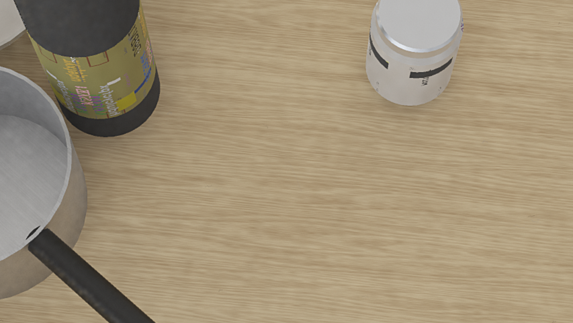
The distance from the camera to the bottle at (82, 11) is 0.844 metres.
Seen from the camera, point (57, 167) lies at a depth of 1.037 metres.
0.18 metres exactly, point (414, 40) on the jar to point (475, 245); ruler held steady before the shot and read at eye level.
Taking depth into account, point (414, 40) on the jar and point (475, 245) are 0.18 metres apart.
